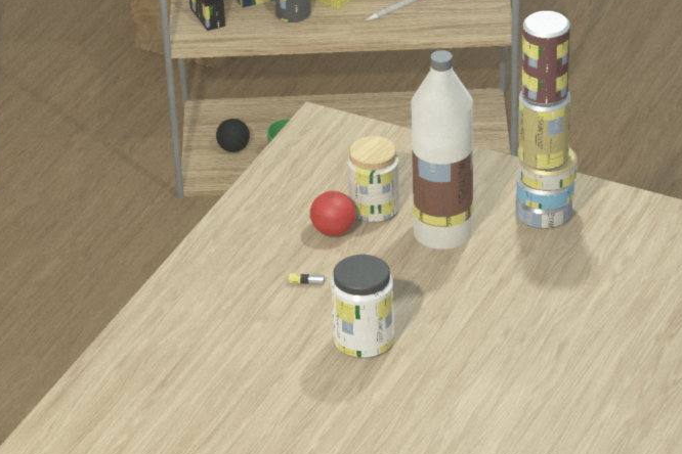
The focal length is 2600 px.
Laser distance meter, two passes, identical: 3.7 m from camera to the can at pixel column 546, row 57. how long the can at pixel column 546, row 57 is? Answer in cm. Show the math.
Depth ≈ 370.0 cm (given)
Edges: (544, 104), (547, 11)
Size in pixels = √((547 - 544)² + (104 - 11)²) = 93 px
Real size = depth × size in pixels / focal length = 370.0 × 93 / 2600 = 13.2 cm
